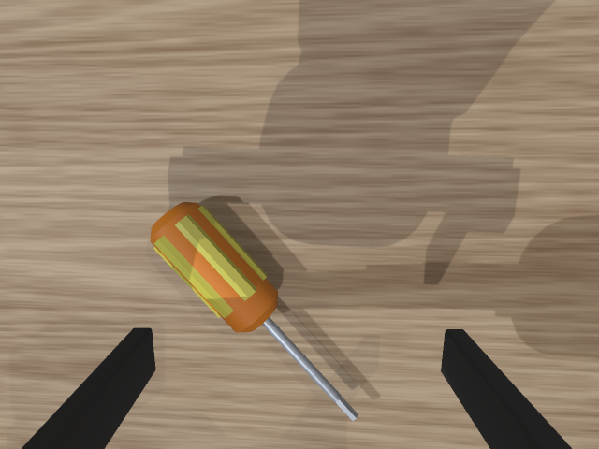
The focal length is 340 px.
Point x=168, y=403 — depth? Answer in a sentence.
The camera is separated from point x=168, y=403 by 14 cm.

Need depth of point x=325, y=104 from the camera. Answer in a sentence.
The depth of point x=325, y=104 is 11.3 cm.

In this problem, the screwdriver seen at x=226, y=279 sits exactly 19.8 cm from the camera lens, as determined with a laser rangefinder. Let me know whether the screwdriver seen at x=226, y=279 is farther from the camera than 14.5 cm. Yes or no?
Yes

